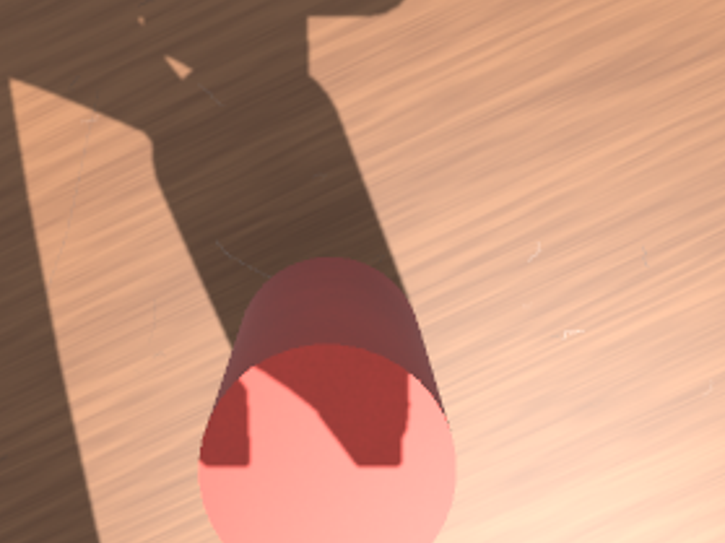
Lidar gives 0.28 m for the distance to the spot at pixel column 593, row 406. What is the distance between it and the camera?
0.28 m

